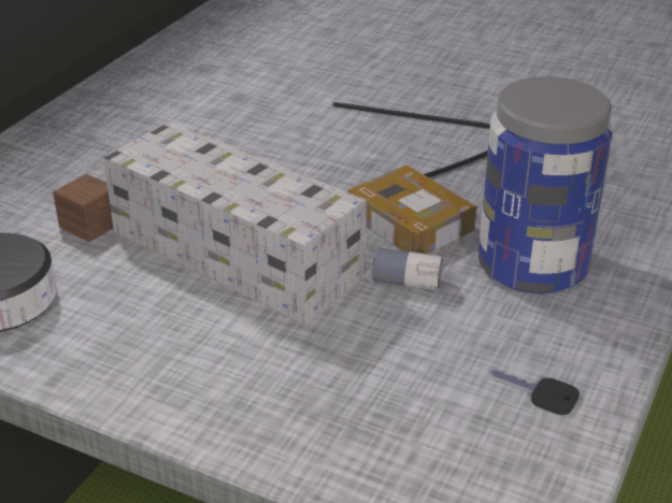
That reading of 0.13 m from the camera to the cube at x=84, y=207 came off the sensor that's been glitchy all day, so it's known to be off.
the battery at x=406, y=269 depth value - 0.79 m
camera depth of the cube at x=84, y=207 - 0.84 m
